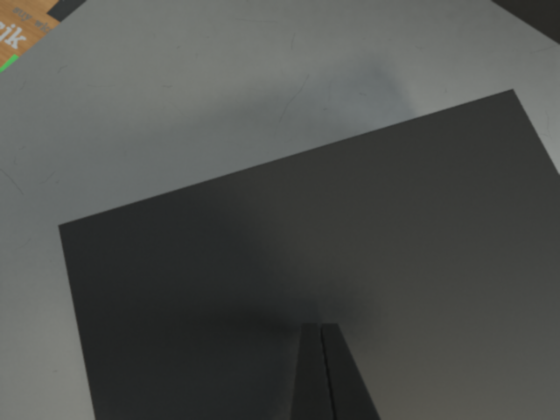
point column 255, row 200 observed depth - 162 mm
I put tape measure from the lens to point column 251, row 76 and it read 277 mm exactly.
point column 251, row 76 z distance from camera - 277 mm
